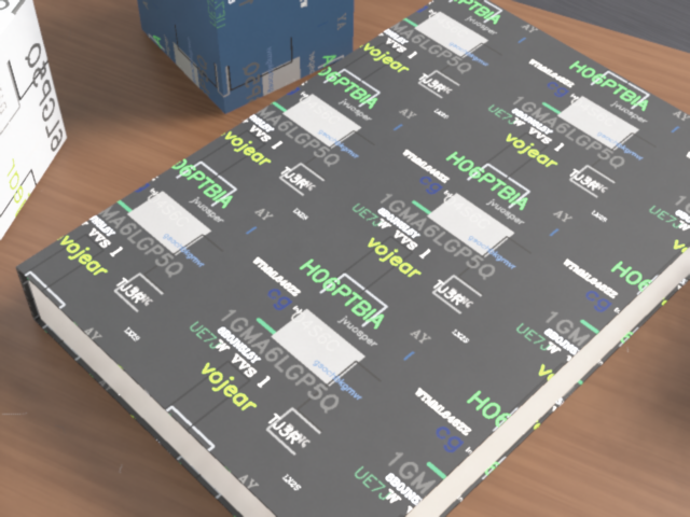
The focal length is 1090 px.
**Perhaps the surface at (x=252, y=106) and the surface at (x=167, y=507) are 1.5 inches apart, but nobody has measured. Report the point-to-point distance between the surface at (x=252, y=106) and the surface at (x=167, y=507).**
approximately 7.7 inches

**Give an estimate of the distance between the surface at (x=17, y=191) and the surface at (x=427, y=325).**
approximately 7 inches

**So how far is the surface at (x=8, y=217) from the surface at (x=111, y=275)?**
approximately 3 inches

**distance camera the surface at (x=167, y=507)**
approximately 14 inches

